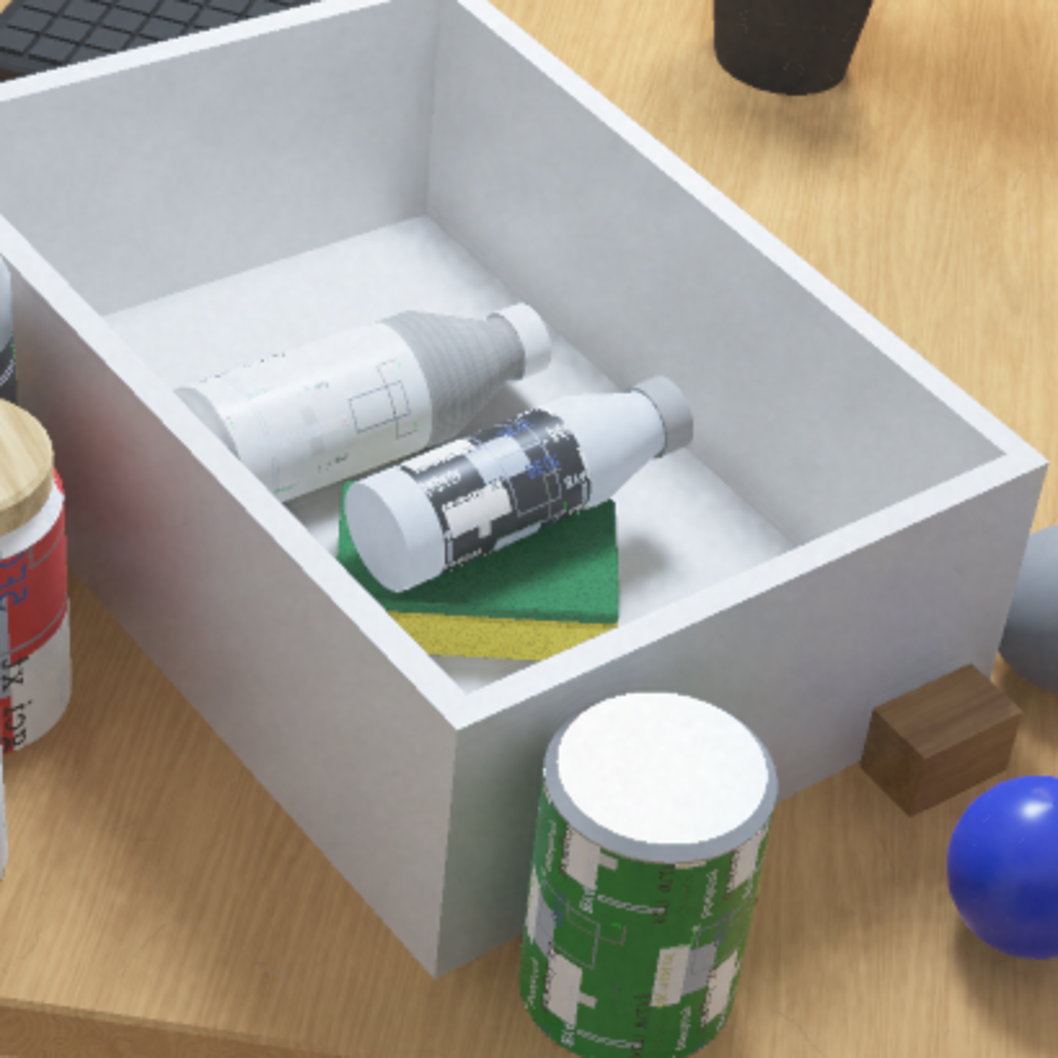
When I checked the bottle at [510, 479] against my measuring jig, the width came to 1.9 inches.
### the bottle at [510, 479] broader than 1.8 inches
yep

